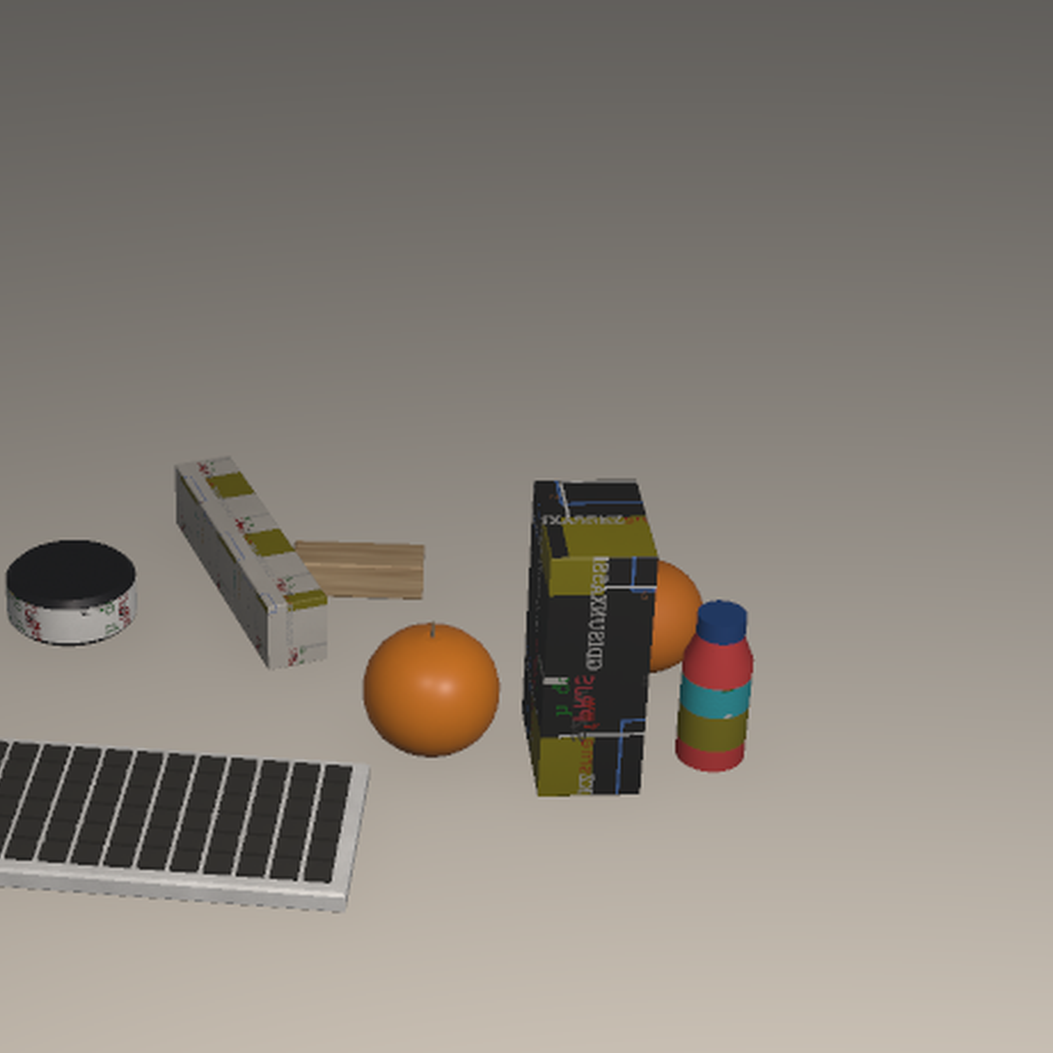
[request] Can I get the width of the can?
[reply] 0.08 m.
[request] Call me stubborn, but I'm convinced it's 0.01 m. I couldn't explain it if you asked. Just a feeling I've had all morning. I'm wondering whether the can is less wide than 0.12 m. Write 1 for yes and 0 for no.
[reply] 1
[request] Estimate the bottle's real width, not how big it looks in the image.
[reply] 0.04 m.
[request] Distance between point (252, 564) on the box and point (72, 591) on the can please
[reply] 0.12 m.
